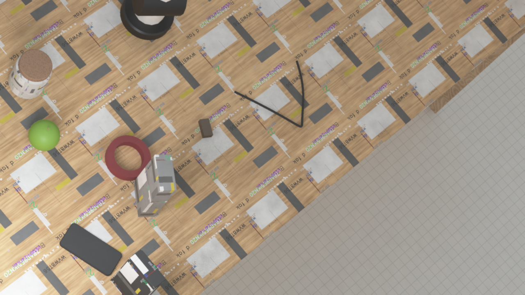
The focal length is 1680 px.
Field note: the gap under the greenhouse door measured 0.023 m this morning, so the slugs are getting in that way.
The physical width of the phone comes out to 0.07 m.
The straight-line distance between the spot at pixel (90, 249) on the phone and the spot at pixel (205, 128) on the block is 0.45 m.
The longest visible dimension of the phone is 0.14 m.
